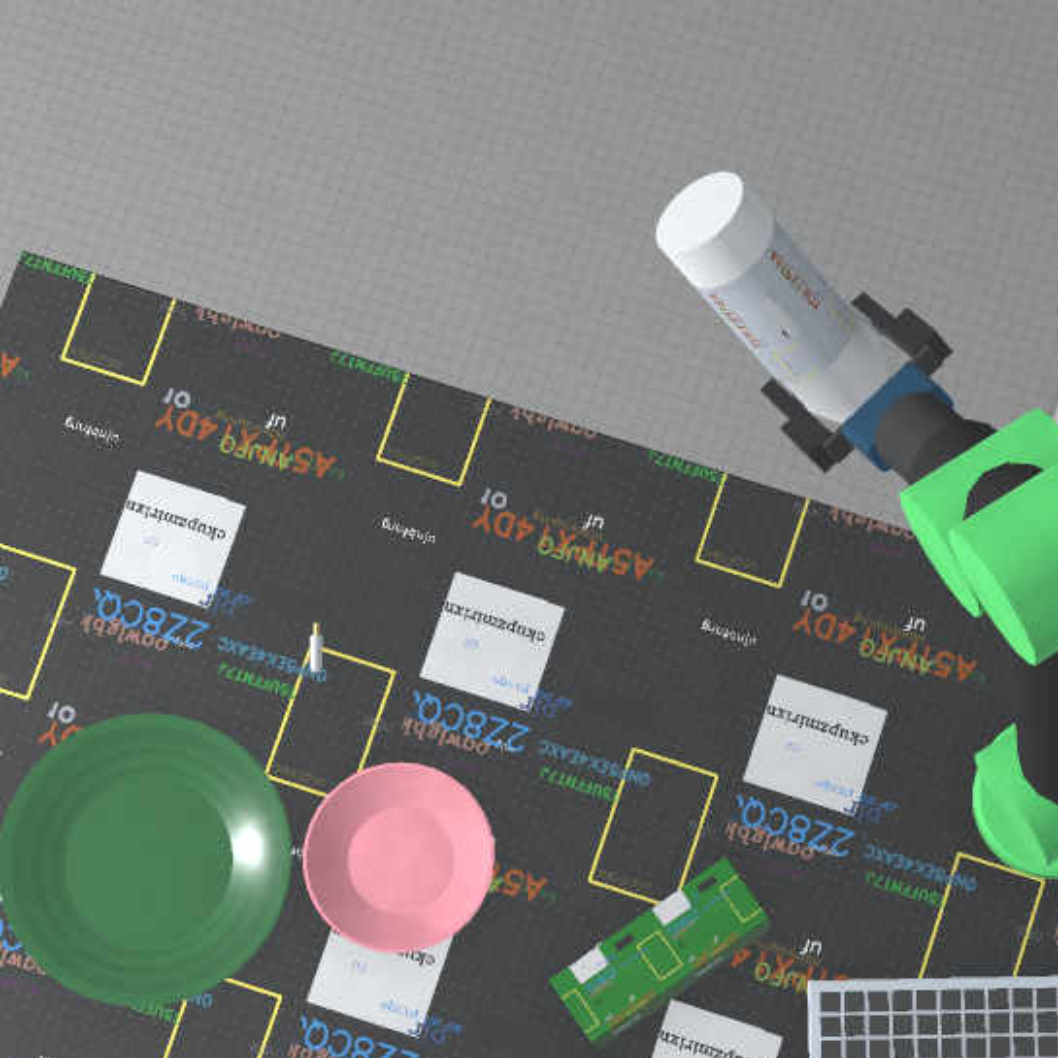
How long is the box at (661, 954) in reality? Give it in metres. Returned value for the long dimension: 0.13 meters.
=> 0.13
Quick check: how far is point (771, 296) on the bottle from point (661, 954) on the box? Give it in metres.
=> 0.41
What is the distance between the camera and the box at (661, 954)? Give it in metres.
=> 2.07
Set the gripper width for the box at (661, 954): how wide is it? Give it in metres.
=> 0.05
